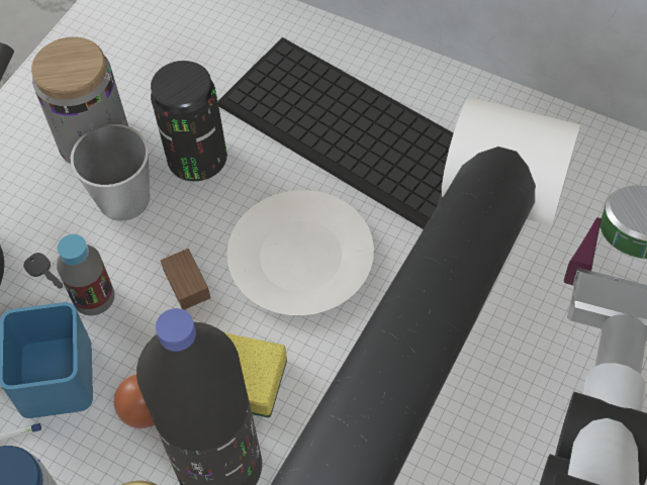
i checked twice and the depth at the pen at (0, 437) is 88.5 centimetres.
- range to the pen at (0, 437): 88.5 centimetres
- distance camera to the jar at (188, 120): 93.5 centimetres
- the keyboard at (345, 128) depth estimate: 102.5 centimetres
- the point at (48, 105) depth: 95.2 centimetres
